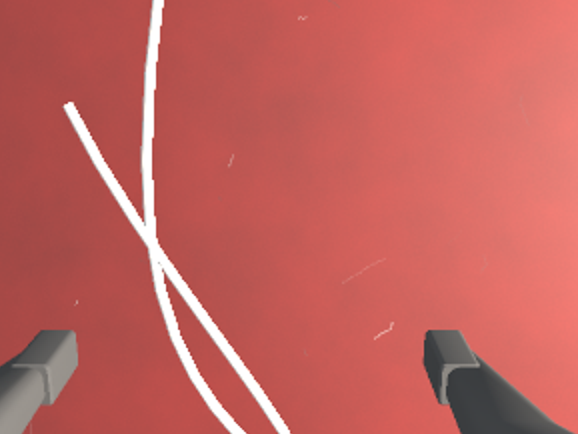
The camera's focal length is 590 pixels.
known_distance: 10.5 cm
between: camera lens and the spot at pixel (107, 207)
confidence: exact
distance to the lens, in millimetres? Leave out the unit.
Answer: 105
